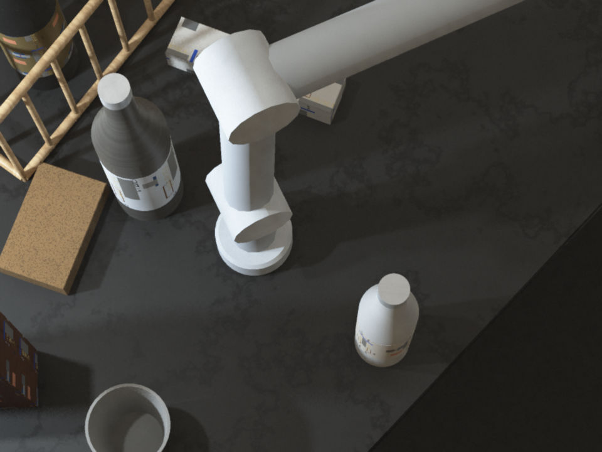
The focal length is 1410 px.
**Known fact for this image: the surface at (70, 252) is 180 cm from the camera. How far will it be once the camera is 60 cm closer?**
120 cm

